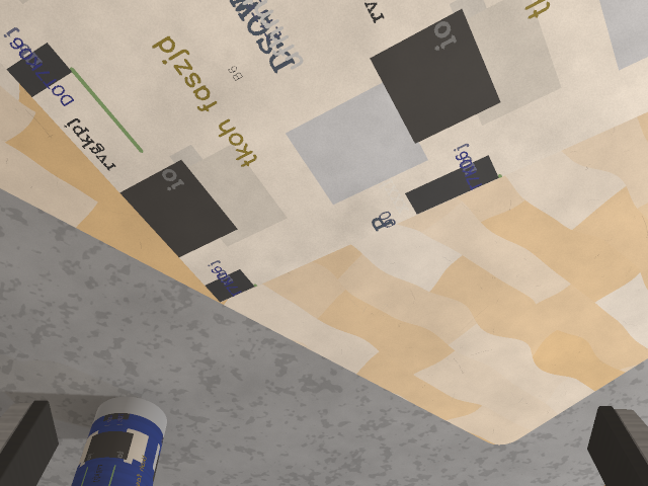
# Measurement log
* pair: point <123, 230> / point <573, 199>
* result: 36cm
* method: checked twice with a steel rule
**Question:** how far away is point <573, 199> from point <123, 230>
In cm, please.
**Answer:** 36cm

